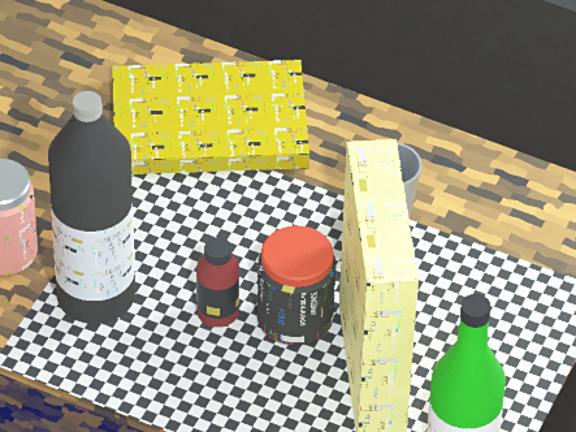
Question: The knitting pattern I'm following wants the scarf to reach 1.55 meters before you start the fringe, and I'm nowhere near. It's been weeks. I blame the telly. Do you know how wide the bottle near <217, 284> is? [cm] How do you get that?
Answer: Distance from the camera ≈ 320.0 cm
Edge pixels: (196, 282), (238, 282)
Size in the image = 238 - 196 = 42 px
Focal length ≈ 2910 px
Actual size = distance from the camera * size in the image / focal length = 320.0 * 42 / 2910 = 4.6 cm
